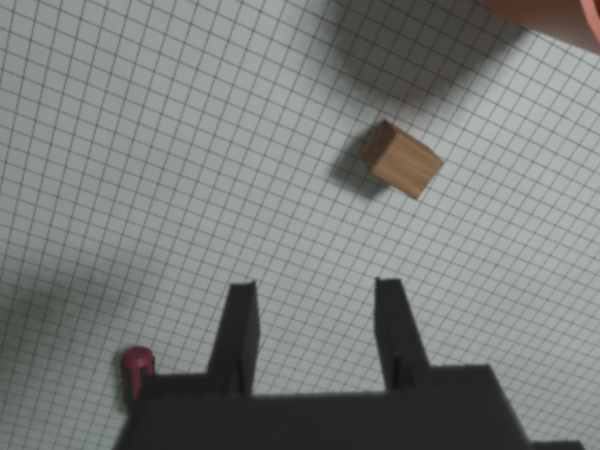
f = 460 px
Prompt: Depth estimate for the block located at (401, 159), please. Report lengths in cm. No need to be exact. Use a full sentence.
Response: The block located at (401, 159) is at a depth of 22 cm.

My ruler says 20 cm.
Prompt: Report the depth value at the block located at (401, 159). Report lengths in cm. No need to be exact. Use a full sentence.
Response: The camera depth at the block located at (401, 159) is 20 cm.

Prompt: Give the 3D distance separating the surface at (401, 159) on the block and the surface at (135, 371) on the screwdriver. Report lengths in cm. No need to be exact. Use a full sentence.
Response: Going straight from the surface at (401, 159) on the block to the surface at (135, 371) on the screwdriver covers 18 cm.

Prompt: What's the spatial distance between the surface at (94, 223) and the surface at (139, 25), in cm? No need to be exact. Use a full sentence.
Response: The vector from the surface at (94, 223) to the surface at (139, 25) has a length of 10 cm.

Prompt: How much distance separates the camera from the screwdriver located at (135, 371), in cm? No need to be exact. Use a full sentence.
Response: Measured from the camera, the screwdriver located at (135, 371) is 26 cm away.

